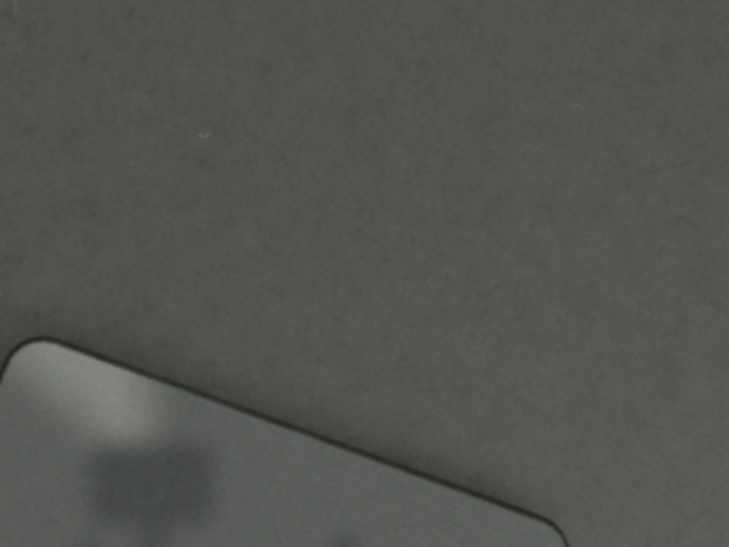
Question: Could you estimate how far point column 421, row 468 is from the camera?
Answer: About 24.2 centimetres

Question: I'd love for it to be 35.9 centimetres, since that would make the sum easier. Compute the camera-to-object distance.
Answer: About 24.2 centimetres

